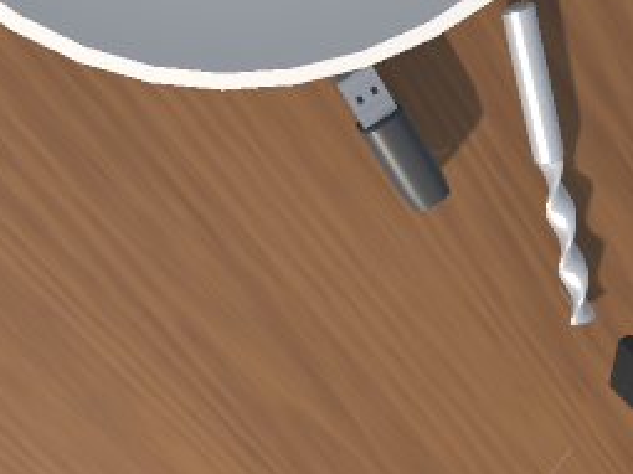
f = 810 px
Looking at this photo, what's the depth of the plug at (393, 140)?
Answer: 0.179 meters.
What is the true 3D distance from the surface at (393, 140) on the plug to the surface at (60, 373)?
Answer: 0.101 meters.
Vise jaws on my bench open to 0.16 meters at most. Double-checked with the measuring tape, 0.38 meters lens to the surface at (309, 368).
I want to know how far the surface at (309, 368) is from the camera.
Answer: 0.38 meters.
